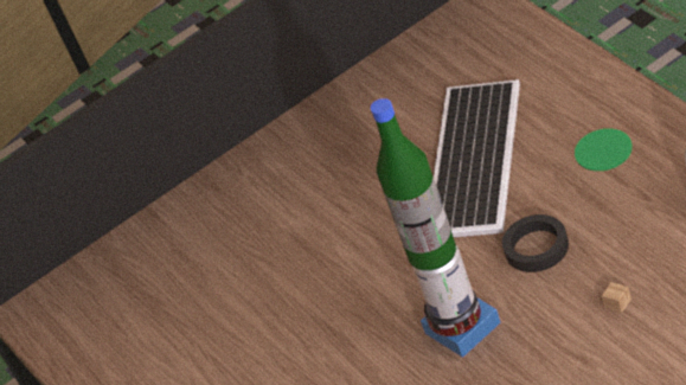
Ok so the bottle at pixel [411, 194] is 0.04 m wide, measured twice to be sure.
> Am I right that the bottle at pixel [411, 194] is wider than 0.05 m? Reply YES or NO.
NO
